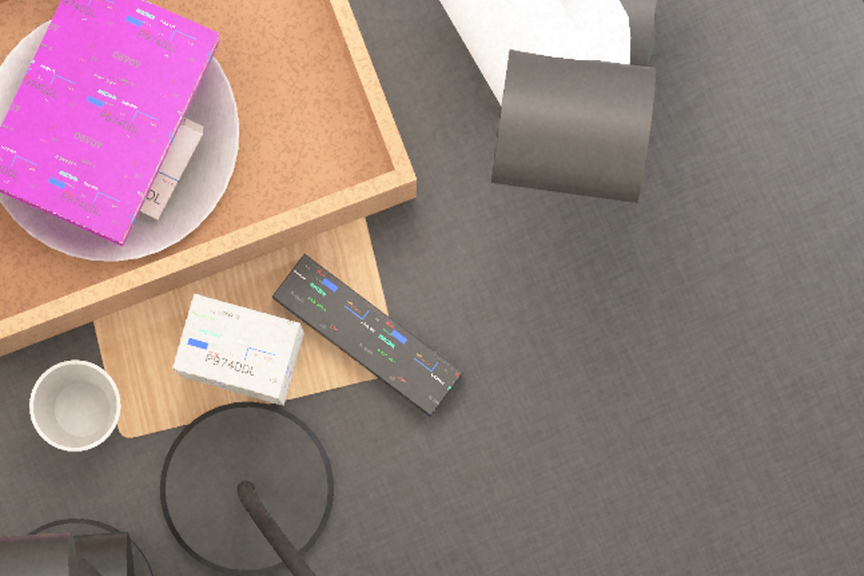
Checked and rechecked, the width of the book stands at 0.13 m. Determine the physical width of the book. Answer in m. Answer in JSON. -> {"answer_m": 0.13}
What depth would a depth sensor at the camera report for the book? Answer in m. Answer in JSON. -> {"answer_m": 3.35}
